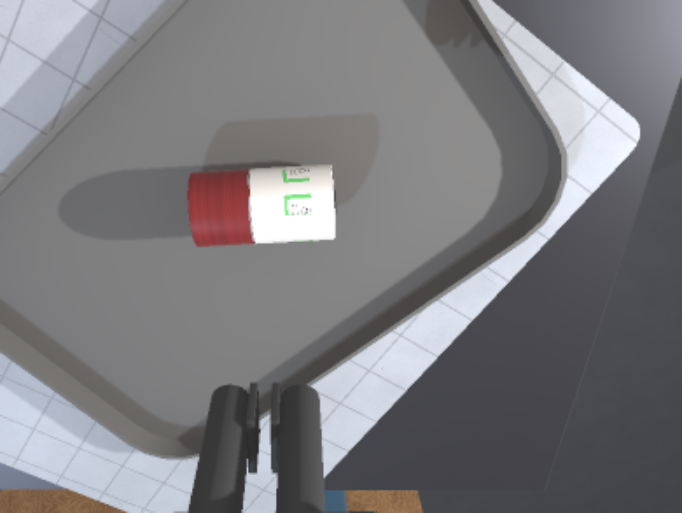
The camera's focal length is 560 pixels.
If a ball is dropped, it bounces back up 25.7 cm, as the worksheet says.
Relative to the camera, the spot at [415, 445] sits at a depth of 34.6 cm.
